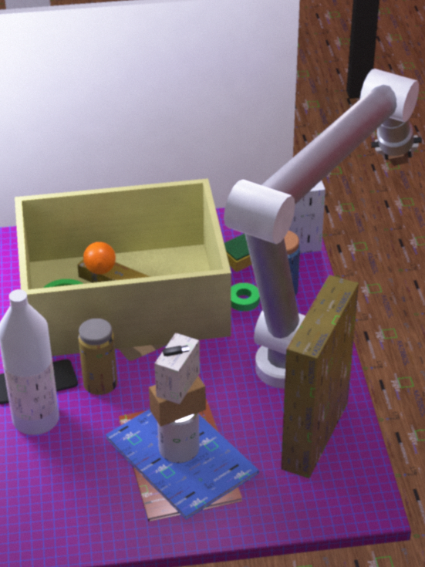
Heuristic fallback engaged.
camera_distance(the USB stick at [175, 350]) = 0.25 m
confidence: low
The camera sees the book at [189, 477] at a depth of 2.34 m.
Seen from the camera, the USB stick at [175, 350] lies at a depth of 2.21 m.
